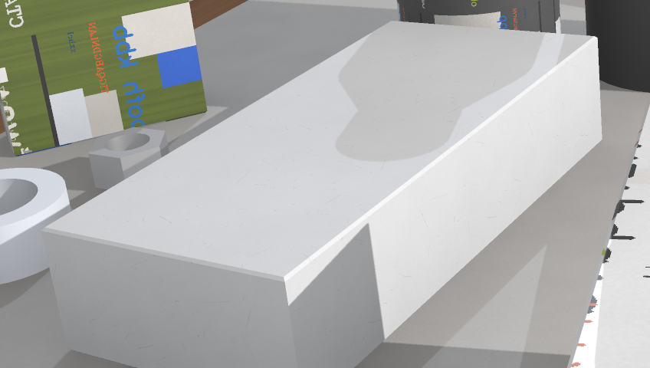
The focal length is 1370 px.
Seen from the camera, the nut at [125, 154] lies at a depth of 0.479m.
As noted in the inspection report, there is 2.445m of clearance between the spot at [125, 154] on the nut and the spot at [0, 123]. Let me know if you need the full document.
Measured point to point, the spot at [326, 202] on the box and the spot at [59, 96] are 0.198m apart.
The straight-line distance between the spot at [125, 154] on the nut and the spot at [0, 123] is 2.445m.
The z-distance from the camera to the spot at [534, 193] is 0.432m.
